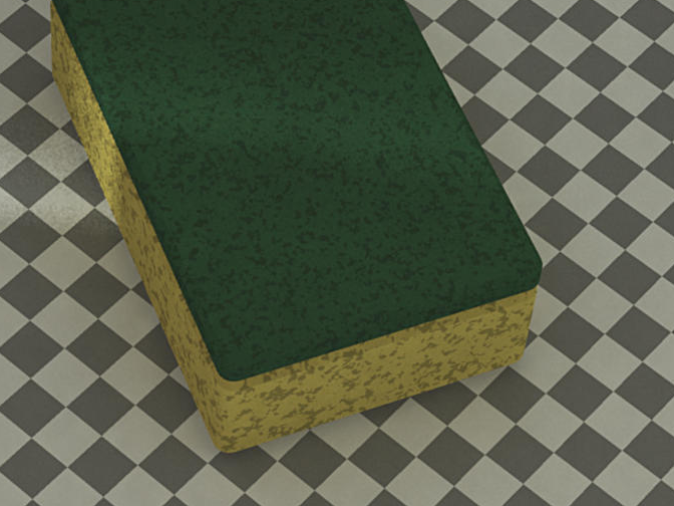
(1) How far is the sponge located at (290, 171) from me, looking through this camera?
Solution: 47.1 cm.
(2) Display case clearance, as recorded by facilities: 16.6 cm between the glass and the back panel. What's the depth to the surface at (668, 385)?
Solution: 48.7 cm.
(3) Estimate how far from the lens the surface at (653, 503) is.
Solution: 47.4 cm.
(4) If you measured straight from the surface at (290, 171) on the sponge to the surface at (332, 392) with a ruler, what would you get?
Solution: 3.7 cm.
